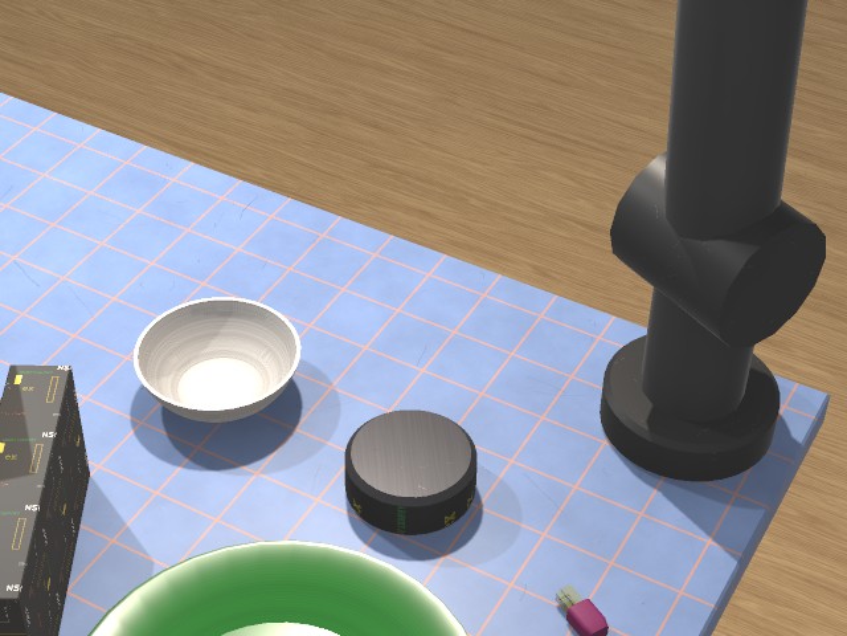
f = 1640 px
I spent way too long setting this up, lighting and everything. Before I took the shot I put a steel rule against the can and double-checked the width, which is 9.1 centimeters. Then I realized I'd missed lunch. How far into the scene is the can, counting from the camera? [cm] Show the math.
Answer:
True span = 9.1 cm (given)
Edges: (346, 472), (475, 472)
Apparent span = 475 − 346 = 129 px
Depth = focal length × true span ÷ apparent span = 1640 × 9.1 ÷ 129 = 115.7 cm
